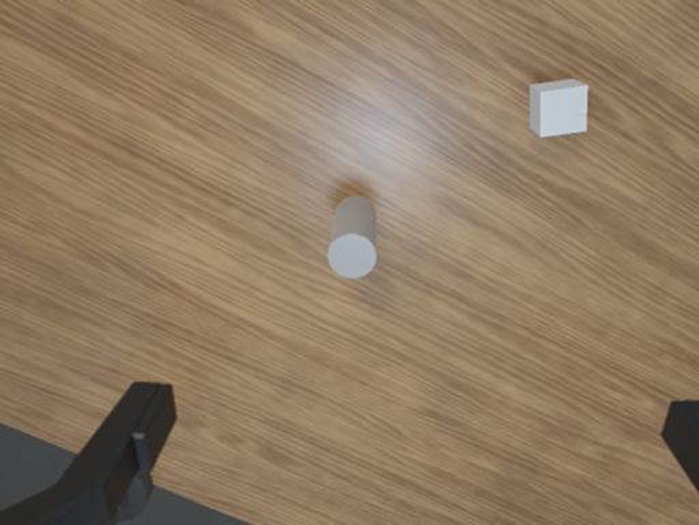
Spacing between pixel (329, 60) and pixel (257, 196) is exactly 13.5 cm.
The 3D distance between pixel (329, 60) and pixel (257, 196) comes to 13.5 cm.
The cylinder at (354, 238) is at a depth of 42.5 cm.
